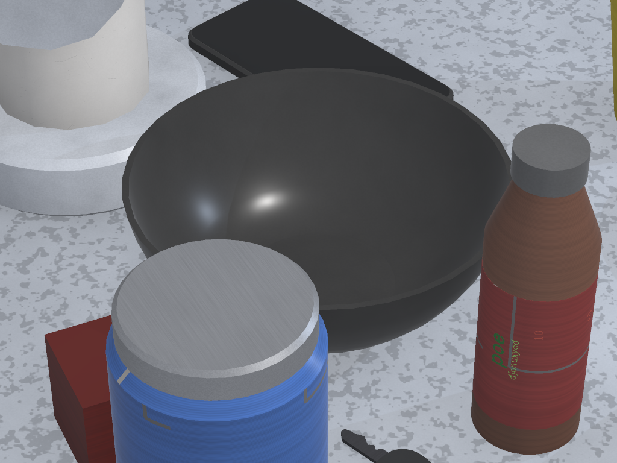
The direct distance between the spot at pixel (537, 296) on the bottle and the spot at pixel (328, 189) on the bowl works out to 19.7 cm.
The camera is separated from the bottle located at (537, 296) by 74.2 cm.
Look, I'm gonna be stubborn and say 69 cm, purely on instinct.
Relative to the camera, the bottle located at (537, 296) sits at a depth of 74.2 cm.
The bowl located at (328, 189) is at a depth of 91.6 cm.
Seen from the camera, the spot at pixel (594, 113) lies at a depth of 98.8 cm.
